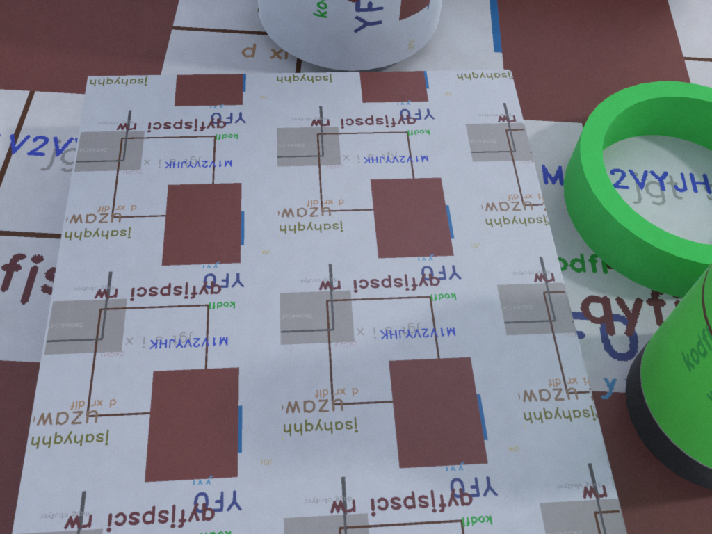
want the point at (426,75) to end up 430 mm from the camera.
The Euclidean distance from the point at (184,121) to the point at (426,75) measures 98 mm.
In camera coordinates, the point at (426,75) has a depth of 309 mm.
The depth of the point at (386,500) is 217 mm.
